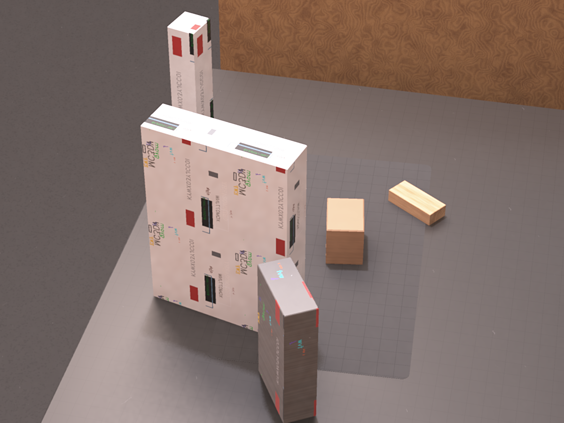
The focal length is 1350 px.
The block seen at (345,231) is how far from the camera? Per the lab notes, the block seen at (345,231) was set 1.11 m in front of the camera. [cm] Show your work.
Distance = 111.0 cm (your figure)
There's nothing to calculate: the depth is 111.0 cm.
